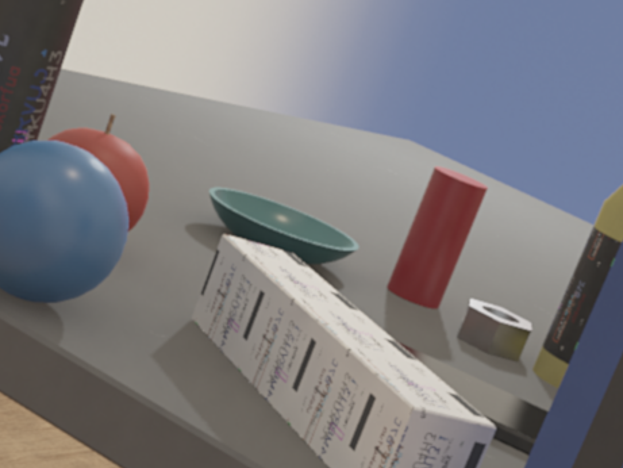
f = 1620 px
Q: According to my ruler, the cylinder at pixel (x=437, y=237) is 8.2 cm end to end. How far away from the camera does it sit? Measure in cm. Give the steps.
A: Actual size ≈ 8.2 cm (from the question)
Edges: (411, 302), (461, 175)
Apparent size = sqrt((461 - 411)^2 + (302 - 175)^2) = 136 px
Distance from the camera = focal length * actual size / apparent size = 1620 * 8.2 / 136 = 97.7 cm
